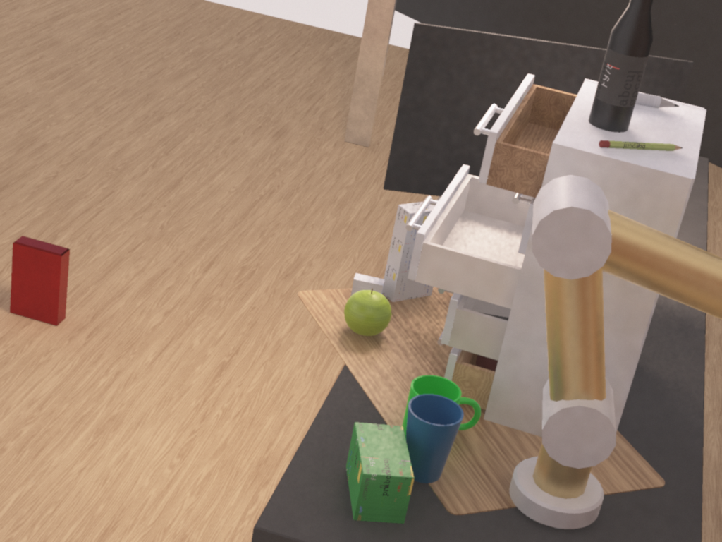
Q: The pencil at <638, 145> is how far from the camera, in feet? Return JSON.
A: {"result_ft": 5.8}
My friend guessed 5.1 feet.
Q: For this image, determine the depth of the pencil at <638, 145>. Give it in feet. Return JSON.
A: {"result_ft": 5.8}
